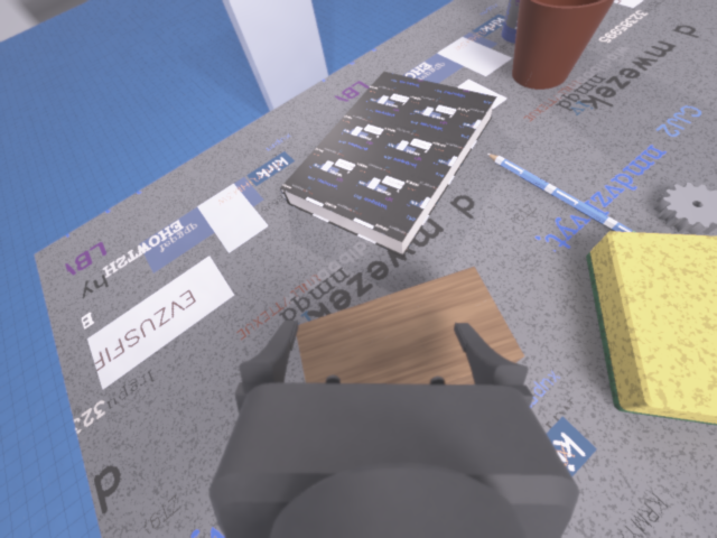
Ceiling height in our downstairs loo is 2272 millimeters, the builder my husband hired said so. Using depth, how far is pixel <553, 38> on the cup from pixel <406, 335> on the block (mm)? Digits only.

316

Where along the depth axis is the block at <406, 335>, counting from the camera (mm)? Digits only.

172

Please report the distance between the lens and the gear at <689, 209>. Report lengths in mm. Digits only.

240

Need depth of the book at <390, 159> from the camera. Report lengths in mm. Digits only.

292

